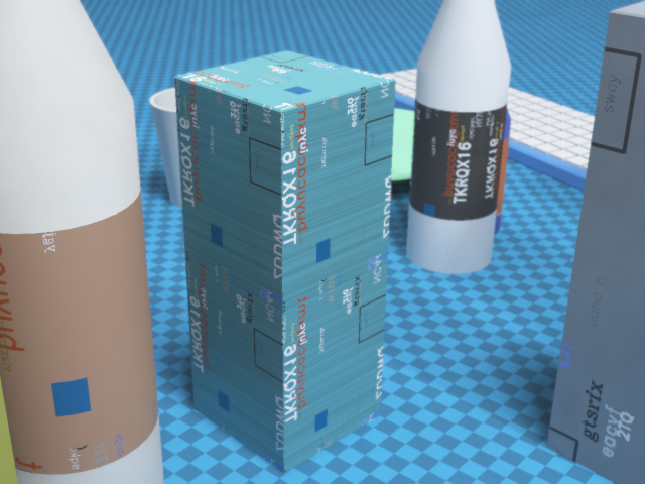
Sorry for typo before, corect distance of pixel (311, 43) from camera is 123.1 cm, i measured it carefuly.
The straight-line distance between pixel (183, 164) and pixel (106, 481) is 14.5 cm.
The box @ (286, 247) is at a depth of 38.8 cm.
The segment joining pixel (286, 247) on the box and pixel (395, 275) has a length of 24.7 cm.
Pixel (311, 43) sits 123.1 cm from the camera.
